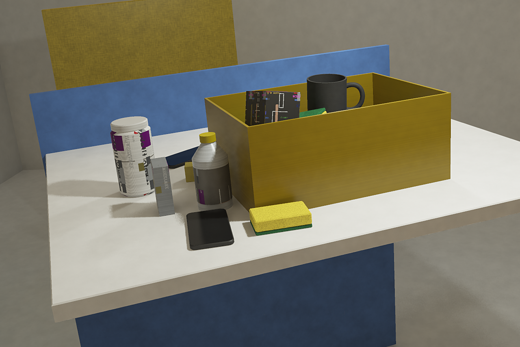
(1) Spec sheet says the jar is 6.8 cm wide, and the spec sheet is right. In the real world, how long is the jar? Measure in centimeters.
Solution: It's 14 cm long.
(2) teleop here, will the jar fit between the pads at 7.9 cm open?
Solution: Yep
